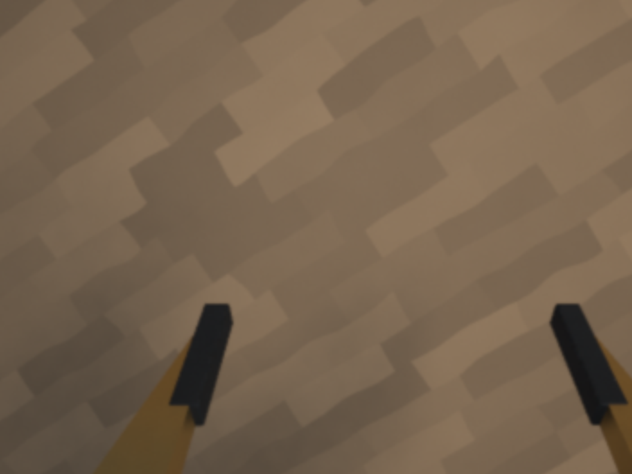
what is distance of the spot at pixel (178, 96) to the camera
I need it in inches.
around 9.9 inches
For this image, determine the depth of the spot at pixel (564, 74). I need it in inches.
around 8.6 inches
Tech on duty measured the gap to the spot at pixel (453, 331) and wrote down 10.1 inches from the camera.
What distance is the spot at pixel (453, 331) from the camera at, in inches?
10.1 inches
